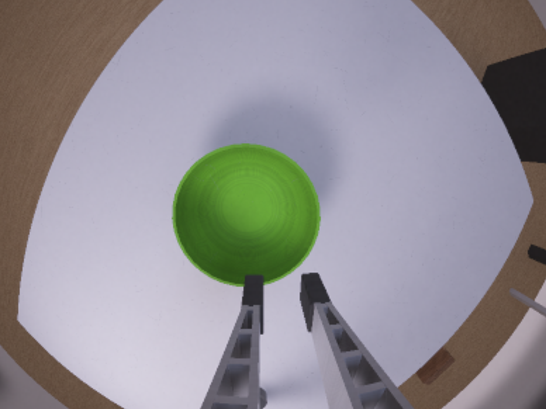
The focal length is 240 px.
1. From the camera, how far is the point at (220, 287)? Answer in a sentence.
The point at (220, 287) sits 276 mm from the camera.
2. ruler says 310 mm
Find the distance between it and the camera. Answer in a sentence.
The depth of the point at (220, 287) is 310 mm.
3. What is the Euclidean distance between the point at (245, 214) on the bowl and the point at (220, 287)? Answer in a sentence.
Taking depth into account, the point at (245, 214) on the bowl and the point at (220, 287) are 113 mm apart.
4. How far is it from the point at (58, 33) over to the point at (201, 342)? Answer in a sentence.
Taking depth into account, the point at (58, 33) and the point at (201, 342) are 2336 mm apart.
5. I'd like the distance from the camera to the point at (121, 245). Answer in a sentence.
The camera is separated from the point at (121, 245) by 288 mm.
